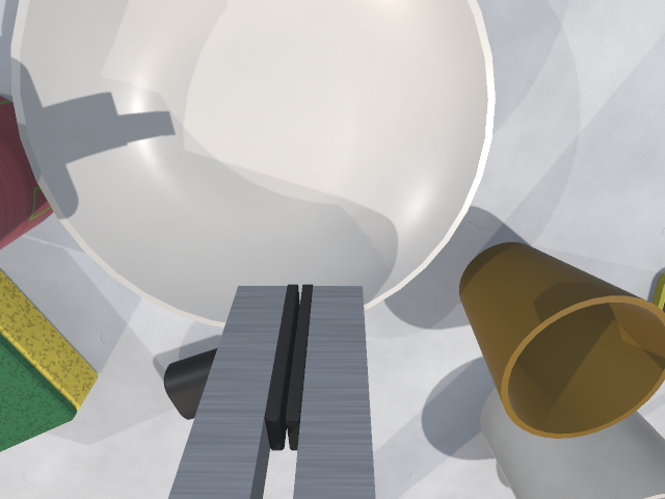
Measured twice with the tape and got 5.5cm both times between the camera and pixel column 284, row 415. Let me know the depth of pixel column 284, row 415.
5.5cm
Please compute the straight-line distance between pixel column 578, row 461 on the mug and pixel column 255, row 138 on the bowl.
17.8cm
